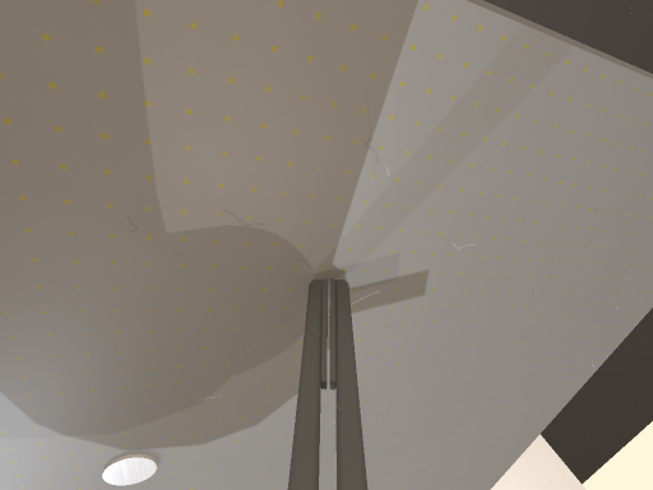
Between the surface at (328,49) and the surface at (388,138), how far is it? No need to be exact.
3 centimeters
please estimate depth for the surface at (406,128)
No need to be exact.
11 centimeters
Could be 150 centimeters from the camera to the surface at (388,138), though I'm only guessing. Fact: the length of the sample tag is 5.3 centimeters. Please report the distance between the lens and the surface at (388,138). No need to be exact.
11 centimeters
